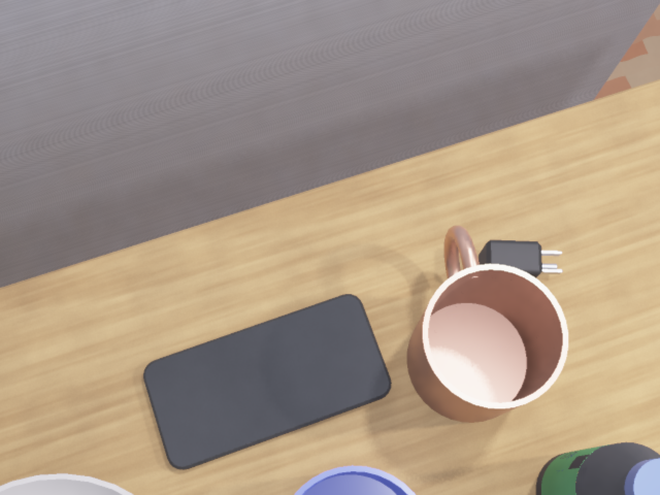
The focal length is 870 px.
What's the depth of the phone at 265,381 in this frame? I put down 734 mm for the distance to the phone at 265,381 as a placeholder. 570 mm.
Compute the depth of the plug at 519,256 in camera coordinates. 568 mm.
